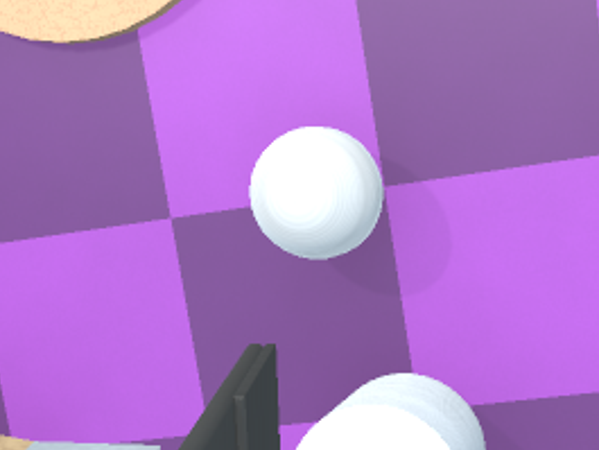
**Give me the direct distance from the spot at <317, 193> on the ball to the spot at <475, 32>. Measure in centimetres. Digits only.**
5.3

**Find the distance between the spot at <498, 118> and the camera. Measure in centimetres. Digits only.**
22.7

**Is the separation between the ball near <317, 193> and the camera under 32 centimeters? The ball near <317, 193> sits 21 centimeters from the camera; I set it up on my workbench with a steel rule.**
yep

